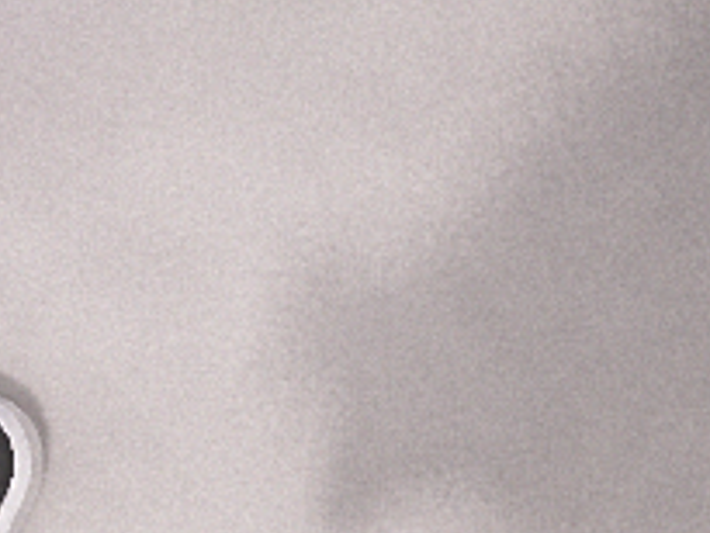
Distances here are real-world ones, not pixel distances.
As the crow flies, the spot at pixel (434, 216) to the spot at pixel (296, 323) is 26mm.
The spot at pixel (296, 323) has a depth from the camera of 181mm.
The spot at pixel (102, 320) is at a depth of 186mm.
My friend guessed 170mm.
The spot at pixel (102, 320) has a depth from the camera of 186mm.
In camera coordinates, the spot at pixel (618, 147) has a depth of 178mm.
